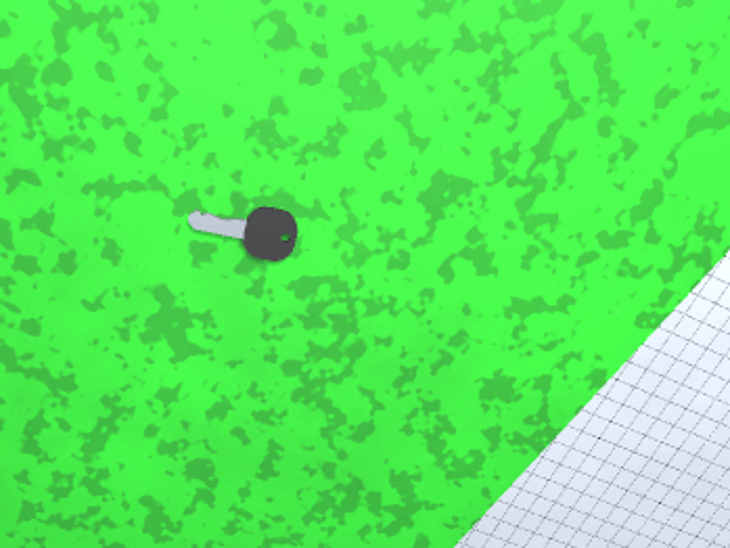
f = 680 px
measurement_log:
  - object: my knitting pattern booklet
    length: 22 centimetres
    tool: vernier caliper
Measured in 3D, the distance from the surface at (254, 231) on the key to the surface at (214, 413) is 9 centimetres.
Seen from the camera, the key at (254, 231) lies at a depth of 28 centimetres.
